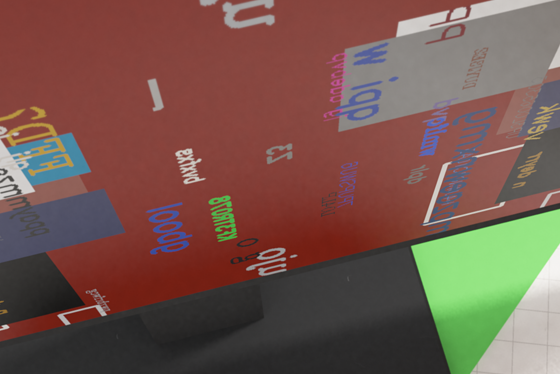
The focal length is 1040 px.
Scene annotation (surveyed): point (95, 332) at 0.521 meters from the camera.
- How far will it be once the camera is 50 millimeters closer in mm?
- 471 millimeters
